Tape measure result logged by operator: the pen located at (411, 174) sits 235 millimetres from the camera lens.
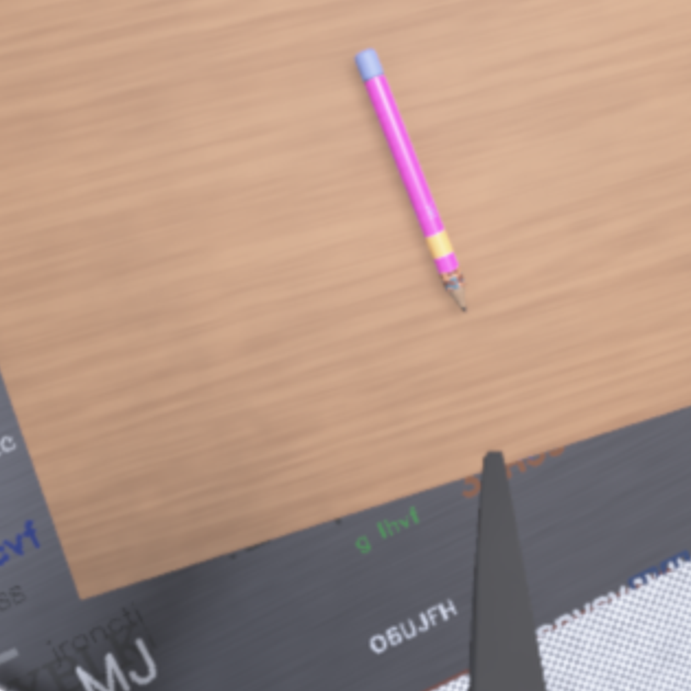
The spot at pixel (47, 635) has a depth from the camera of 264 millimetres.
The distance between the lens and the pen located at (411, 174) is 235 millimetres.
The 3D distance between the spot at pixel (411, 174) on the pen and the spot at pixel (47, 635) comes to 191 millimetres.
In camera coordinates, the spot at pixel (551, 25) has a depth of 236 millimetres.
